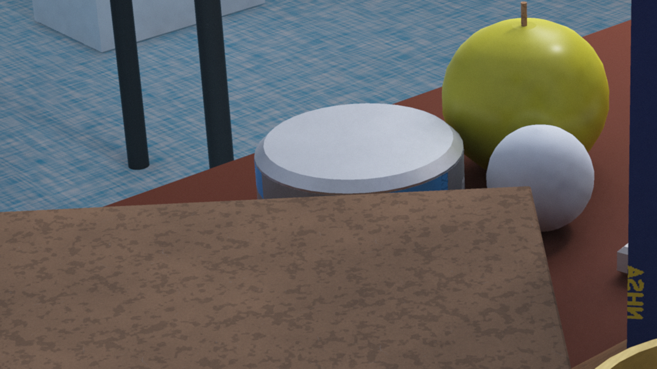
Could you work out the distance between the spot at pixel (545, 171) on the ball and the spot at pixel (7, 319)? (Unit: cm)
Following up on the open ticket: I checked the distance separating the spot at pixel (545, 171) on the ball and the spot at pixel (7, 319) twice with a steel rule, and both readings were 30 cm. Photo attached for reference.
30 centimetres
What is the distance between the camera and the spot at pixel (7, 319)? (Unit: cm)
79.4 centimetres
